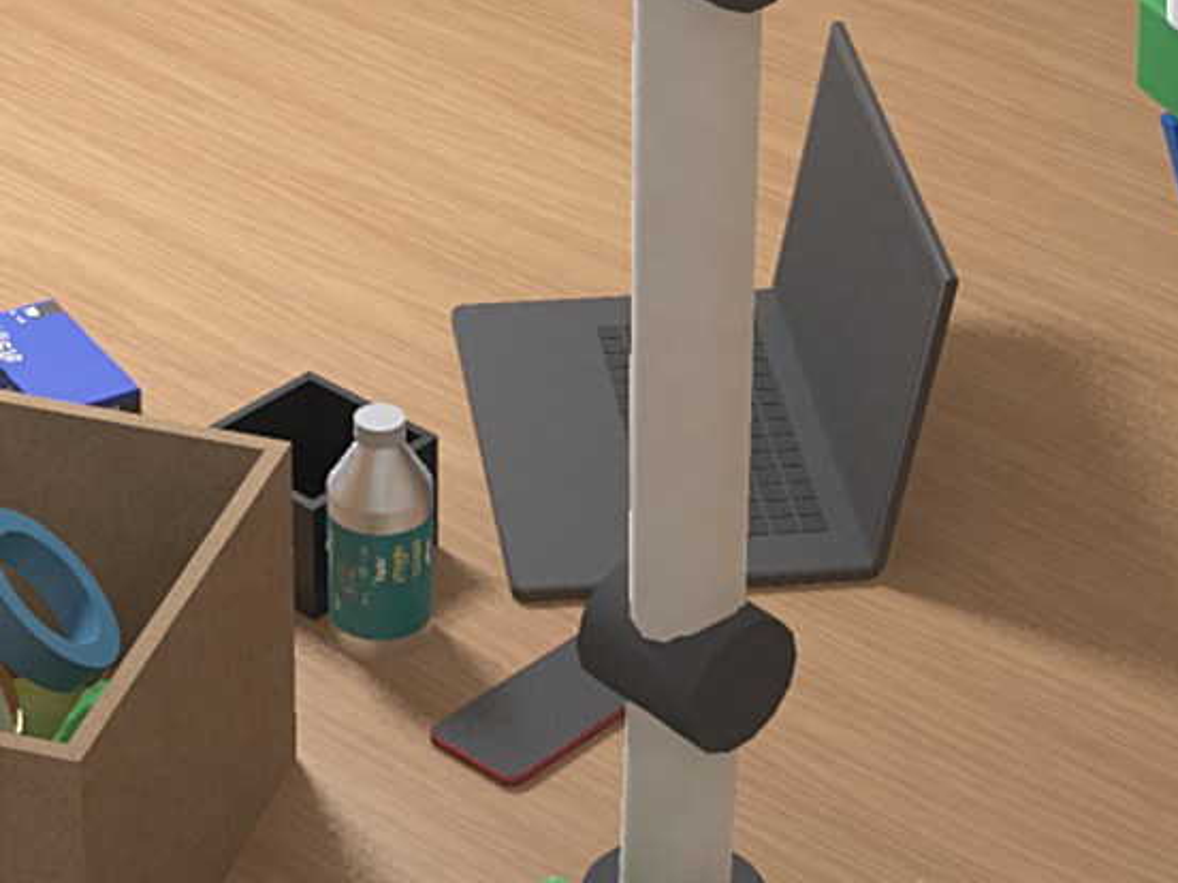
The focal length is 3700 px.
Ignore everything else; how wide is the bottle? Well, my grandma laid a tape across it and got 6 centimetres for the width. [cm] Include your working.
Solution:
True size = 6.0 cm (as stated)
Answer: 6.0 cm
